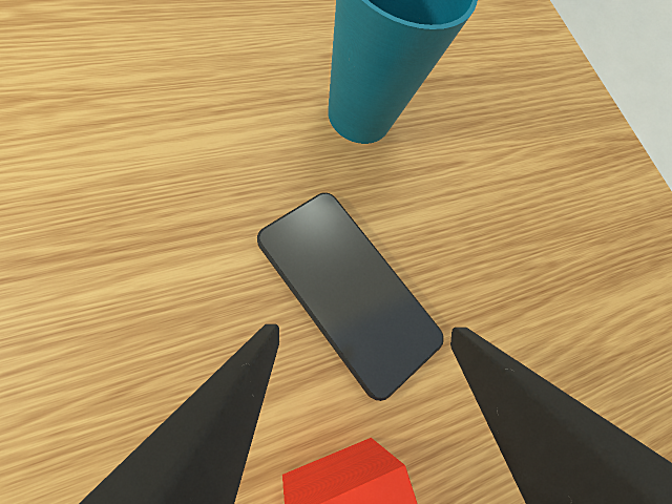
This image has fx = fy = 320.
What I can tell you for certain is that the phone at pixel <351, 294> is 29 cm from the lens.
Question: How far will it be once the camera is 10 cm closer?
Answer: 19 cm

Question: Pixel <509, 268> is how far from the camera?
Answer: Approximately 34.2 cm

